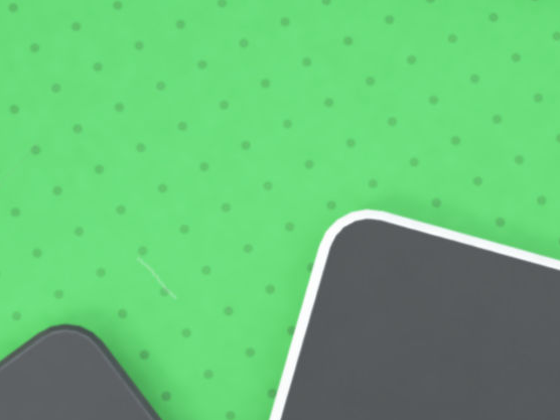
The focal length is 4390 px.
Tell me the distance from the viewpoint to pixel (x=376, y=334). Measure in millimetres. About 904 mm.
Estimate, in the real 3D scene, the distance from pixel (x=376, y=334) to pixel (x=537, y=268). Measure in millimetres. About 36 mm.
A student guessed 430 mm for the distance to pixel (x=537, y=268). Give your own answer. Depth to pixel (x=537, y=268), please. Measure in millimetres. About 907 mm.
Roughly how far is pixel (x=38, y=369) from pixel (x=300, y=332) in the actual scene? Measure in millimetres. About 54 mm.
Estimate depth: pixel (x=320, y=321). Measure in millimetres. About 905 mm.
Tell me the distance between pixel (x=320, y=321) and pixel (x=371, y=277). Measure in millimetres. About 14 mm.
